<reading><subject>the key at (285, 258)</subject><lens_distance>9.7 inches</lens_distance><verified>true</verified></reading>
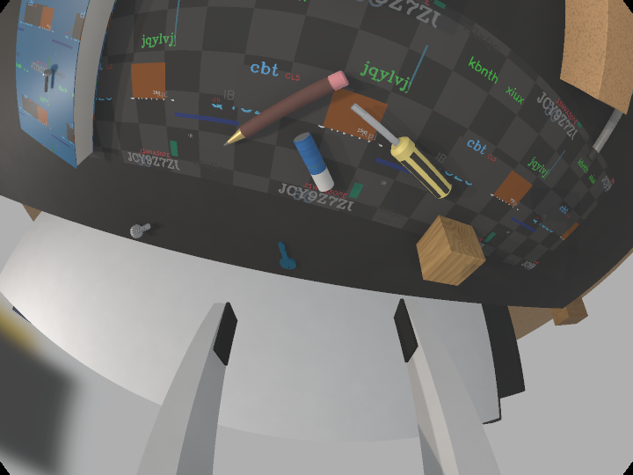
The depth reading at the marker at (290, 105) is 4.9 inches.
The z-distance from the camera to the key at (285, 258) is 9.7 inches.
